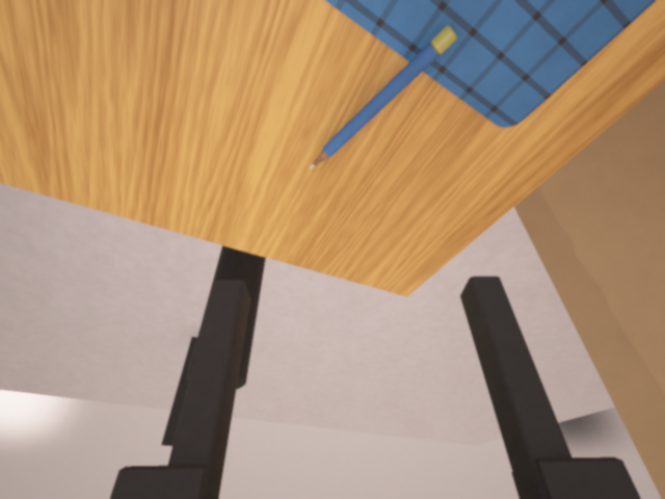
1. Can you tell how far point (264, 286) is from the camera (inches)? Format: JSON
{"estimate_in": 78}
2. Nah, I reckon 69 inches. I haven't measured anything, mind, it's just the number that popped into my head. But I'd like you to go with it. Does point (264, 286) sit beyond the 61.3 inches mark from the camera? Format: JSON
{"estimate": true}
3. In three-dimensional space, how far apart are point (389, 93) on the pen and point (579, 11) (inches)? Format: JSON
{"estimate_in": 4}
